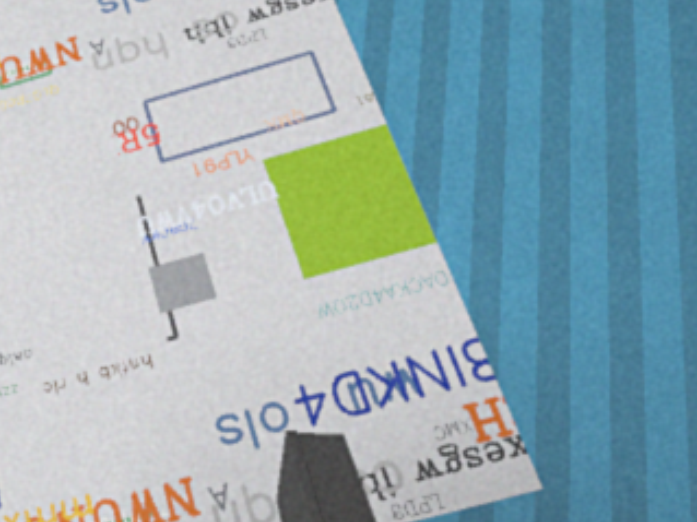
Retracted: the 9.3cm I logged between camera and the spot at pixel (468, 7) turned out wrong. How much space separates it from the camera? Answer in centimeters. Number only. 32.2
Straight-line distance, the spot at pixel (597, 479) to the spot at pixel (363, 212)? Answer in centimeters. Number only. 11.2
